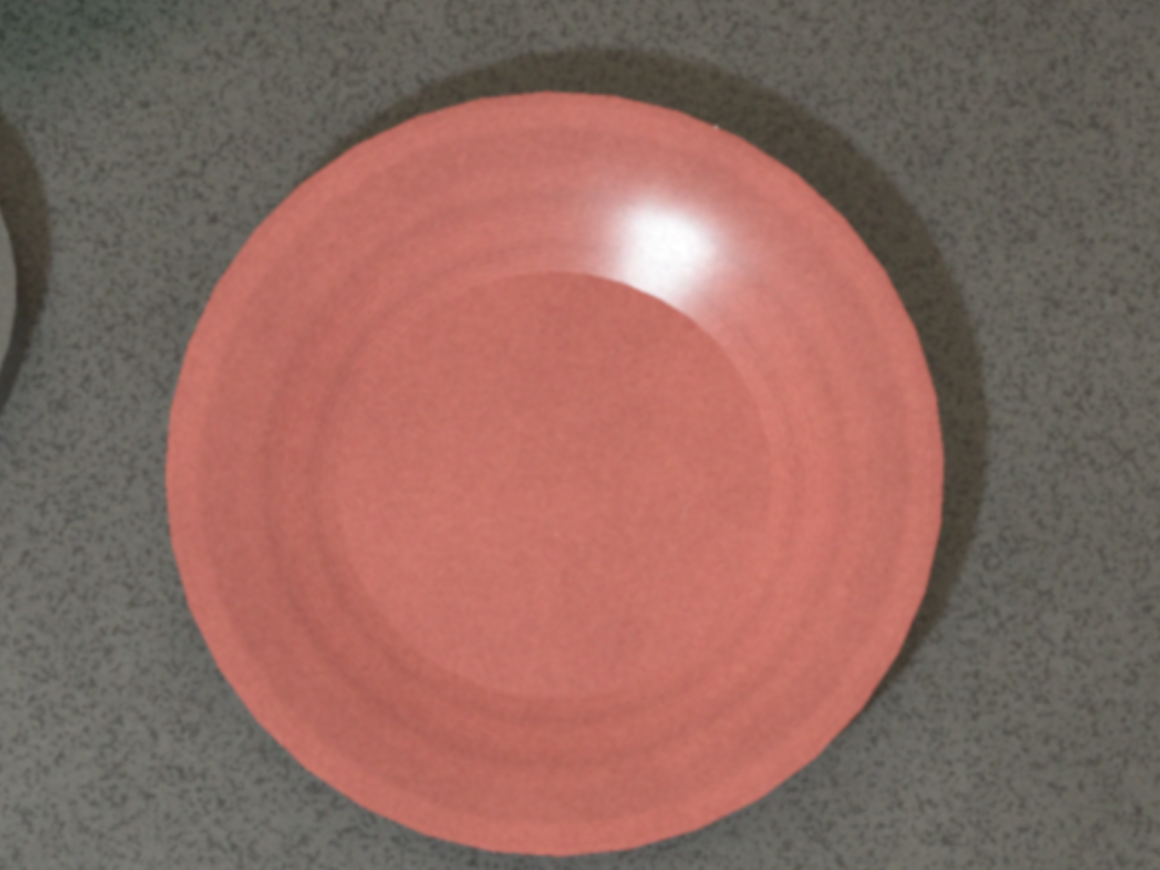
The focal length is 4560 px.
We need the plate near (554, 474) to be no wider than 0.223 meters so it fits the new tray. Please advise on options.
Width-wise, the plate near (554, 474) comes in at 0.186 meters.
